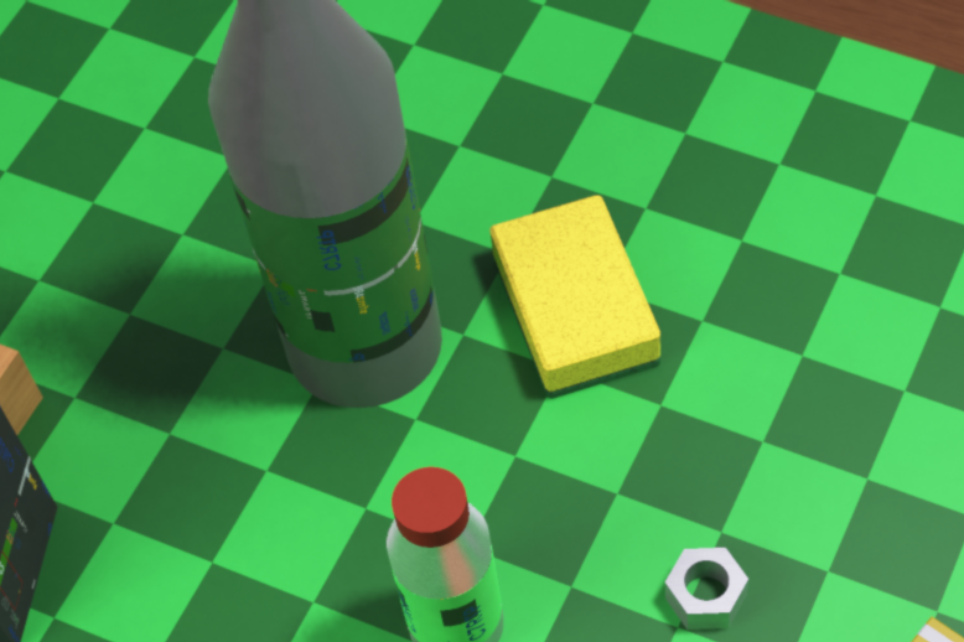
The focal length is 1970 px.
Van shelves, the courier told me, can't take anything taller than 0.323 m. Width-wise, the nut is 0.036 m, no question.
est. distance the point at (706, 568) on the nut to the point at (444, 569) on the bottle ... 0.142 m
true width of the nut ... 0.036 m
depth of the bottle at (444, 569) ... 0.804 m
